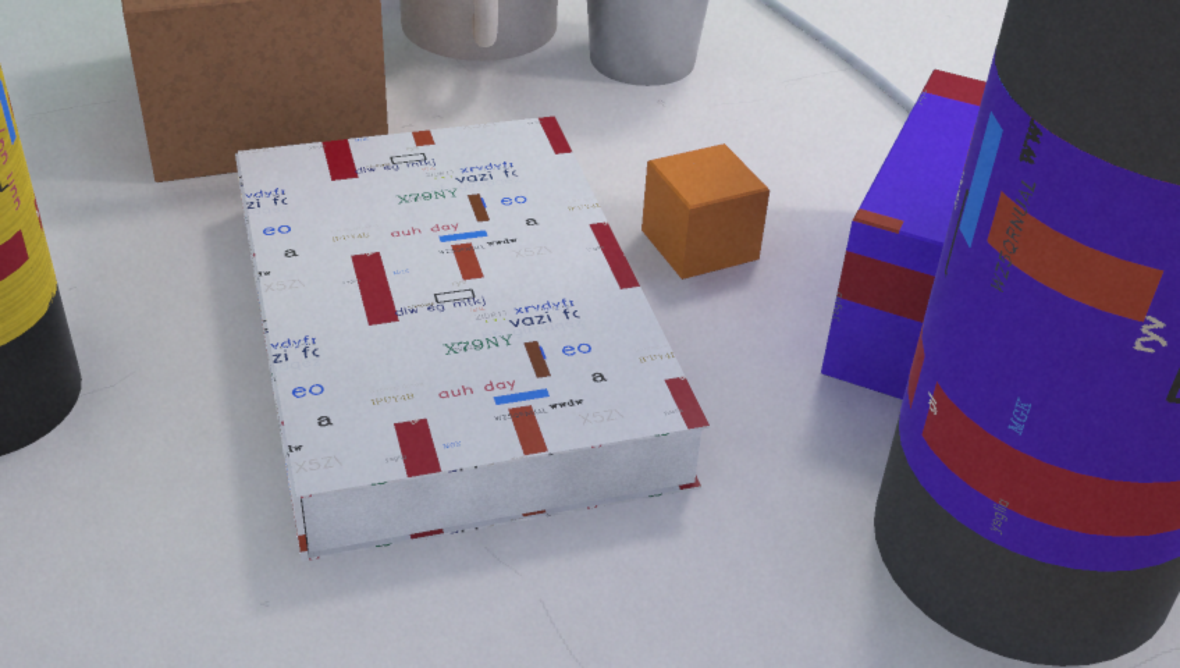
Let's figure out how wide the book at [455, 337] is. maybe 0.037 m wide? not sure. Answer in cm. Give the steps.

Distance ~ 43.3 cm
Opposite edges: (267, 357), (643, 294)
Size in the image = sqrt((643 - 267)**2 + (357 - 294)**2) = 381 px
Focal length ~ 1370 px
Physical size = distance * size in the image / focal length = 43.3 * 381 / 1370 = 12.0 cm
